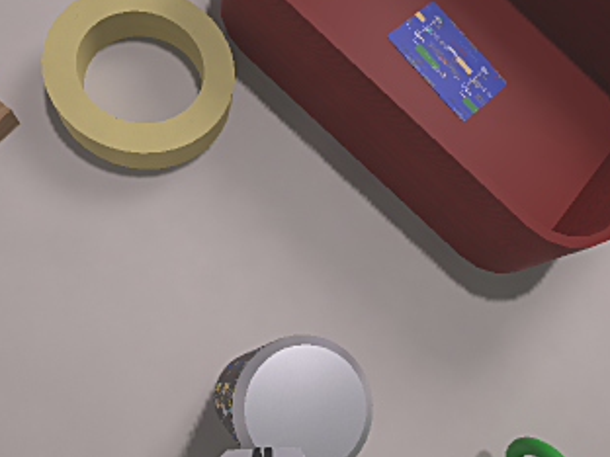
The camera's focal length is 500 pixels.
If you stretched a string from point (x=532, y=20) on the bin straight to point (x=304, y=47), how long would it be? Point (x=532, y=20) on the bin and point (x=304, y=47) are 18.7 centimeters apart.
18.7 centimeters
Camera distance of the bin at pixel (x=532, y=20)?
35.9 centimeters
